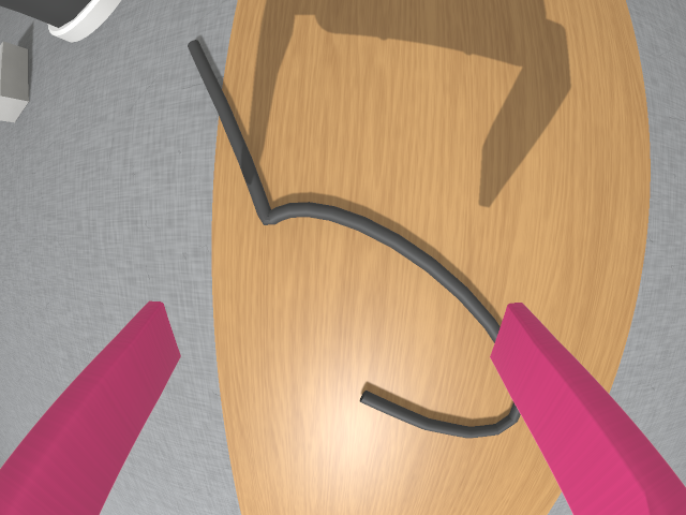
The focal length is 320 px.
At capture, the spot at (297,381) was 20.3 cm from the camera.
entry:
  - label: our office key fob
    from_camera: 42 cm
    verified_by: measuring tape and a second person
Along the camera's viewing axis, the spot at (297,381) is 20.3 cm out.
